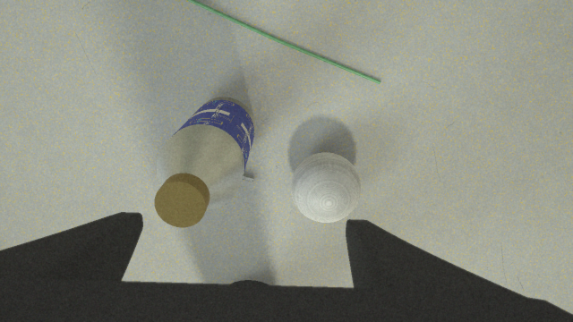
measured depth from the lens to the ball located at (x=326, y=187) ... 34 centimeters
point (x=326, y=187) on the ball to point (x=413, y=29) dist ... 16 centimeters
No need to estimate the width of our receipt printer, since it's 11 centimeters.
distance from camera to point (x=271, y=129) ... 38 centimeters
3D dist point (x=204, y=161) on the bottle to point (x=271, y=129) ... 15 centimeters
